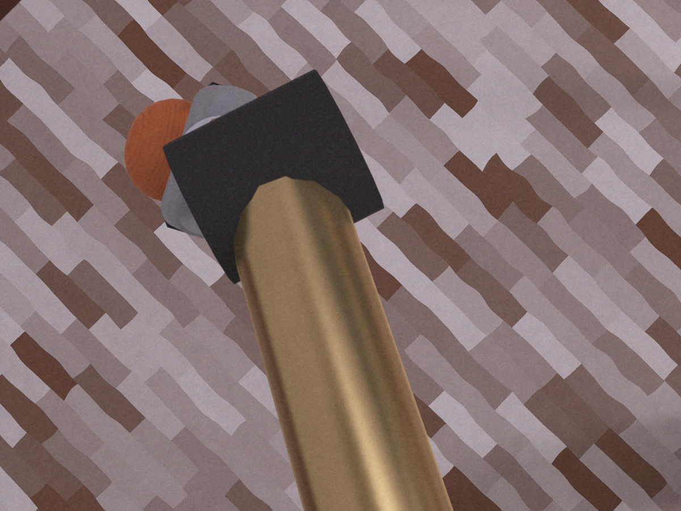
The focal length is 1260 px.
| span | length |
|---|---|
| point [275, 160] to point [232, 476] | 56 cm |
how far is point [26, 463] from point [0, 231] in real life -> I get 22.2 cm.
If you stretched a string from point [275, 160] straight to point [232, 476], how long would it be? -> It comes to 56 cm.
